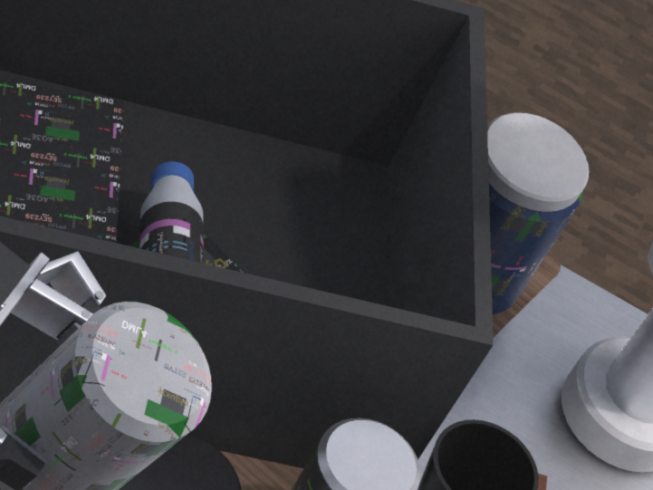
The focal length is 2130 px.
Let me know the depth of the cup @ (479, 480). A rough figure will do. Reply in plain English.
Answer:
Roughly 142 centimeters.
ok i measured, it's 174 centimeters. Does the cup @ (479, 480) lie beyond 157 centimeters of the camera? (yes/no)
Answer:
yes
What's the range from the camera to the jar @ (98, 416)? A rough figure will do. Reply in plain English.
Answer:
Depth: 120 centimeters.
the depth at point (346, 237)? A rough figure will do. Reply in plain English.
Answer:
It's 191 centimeters away.
